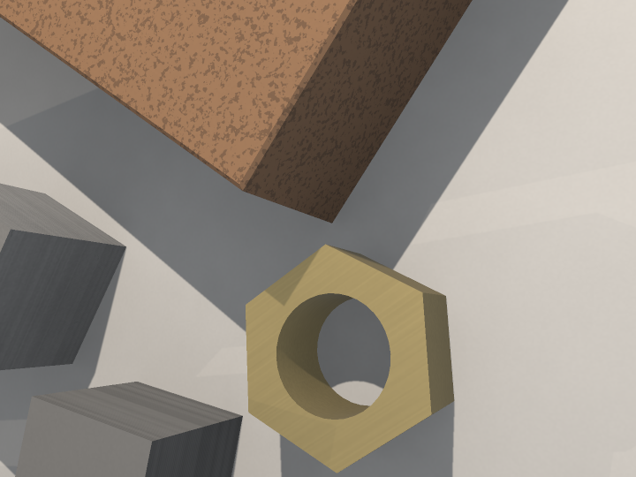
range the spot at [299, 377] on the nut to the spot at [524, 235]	56 millimeters
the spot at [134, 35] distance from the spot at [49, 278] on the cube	67 millimeters
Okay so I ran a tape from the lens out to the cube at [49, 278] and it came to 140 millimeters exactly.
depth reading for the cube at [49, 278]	140 millimeters
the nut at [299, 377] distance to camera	120 millimeters
